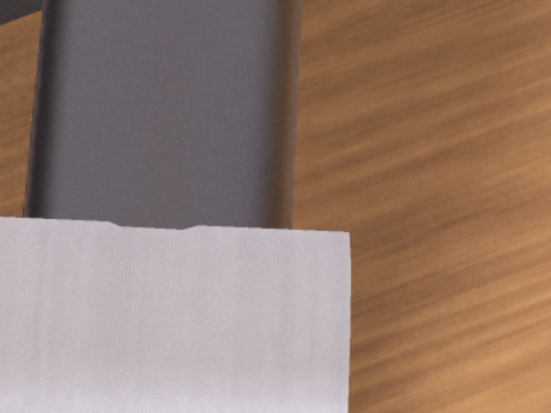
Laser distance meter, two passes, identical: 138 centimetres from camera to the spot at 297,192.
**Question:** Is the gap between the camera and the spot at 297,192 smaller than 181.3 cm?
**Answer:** Yes.

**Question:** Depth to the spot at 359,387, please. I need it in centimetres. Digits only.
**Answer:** 135.9

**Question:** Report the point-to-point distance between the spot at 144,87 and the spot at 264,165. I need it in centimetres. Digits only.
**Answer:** 2.5

